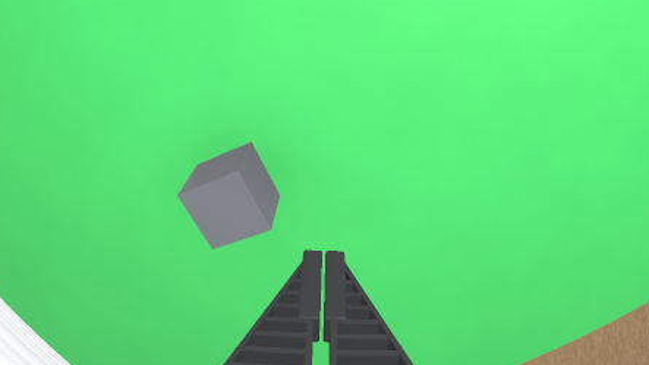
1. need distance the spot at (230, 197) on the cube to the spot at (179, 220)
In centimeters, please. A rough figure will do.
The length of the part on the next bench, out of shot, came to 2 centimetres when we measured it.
Straight line: 6 centimetres.
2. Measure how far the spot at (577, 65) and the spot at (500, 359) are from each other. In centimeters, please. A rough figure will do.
The distance is about 22 centimetres.
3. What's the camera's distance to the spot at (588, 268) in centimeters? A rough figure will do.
About 24 centimetres from the camera.
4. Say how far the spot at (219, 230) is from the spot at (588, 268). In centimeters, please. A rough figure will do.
Looks like 23 centimetres.
